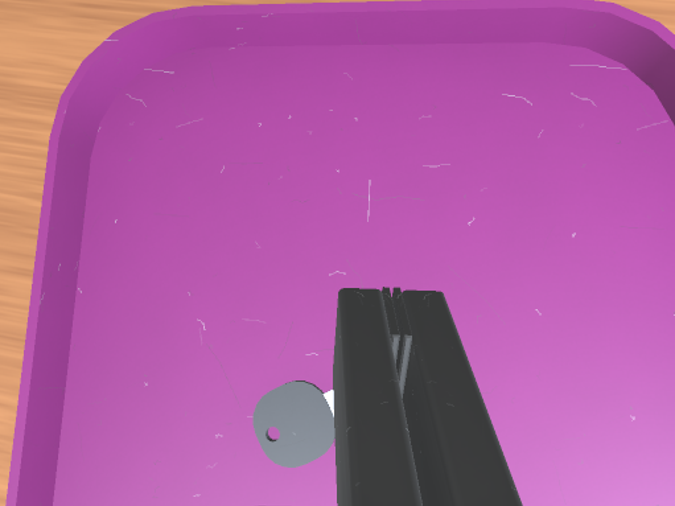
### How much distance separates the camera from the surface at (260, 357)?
15.4cm

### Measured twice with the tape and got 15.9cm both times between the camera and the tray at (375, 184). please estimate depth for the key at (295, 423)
14.7cm

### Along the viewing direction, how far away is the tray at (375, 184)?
15.9cm

